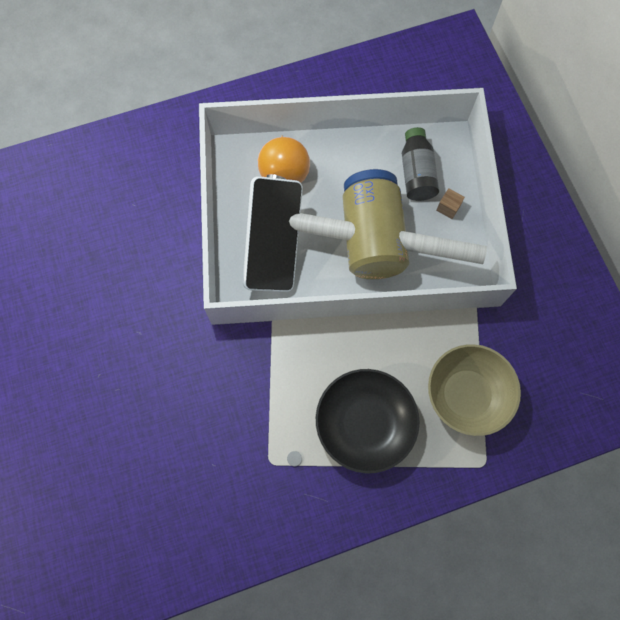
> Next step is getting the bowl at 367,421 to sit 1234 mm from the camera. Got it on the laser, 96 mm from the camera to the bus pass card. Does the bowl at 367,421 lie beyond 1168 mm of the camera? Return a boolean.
False
